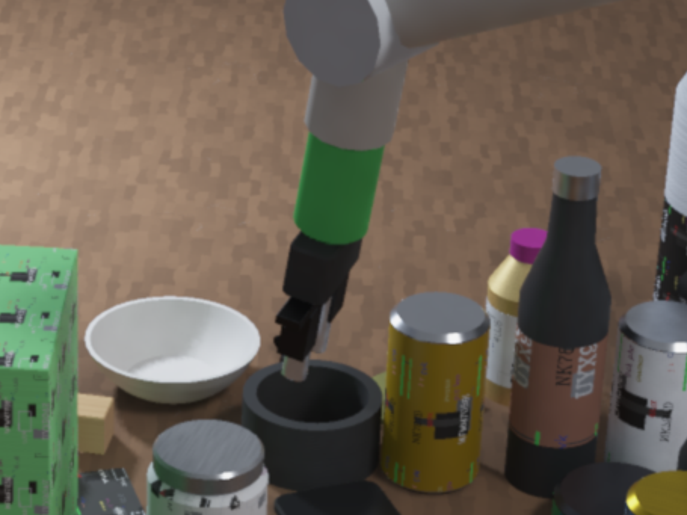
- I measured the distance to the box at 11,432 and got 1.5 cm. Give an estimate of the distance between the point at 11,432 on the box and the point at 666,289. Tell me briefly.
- ~0.55 m
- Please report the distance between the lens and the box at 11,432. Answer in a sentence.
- Roughly 1.52 m. The 1.5 cm figure must have the wrong number or unit.
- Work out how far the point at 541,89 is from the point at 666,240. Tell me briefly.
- Looks like 0.55 m.
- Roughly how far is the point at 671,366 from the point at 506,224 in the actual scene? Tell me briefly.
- Close to 0.43 m.
